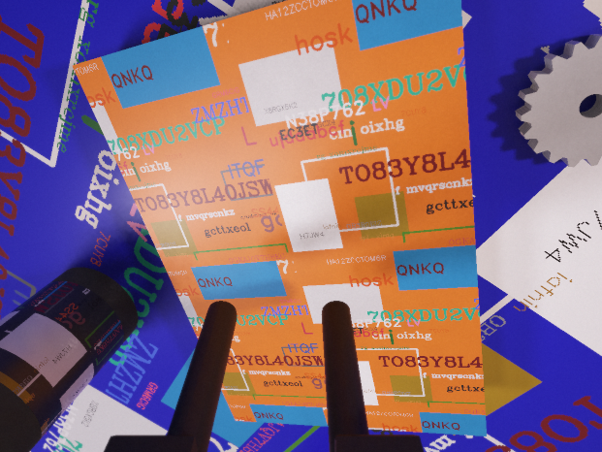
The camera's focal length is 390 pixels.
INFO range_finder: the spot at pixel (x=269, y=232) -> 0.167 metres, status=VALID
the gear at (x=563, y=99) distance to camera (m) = 0.133
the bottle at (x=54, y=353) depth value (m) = 0.2
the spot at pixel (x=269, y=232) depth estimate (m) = 0.167
